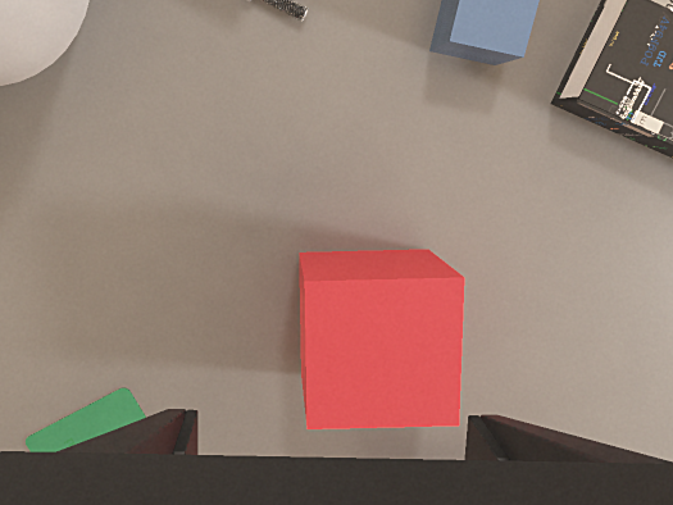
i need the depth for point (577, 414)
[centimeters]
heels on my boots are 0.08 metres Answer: 30.4 cm
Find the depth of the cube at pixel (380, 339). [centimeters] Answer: 23.2 cm
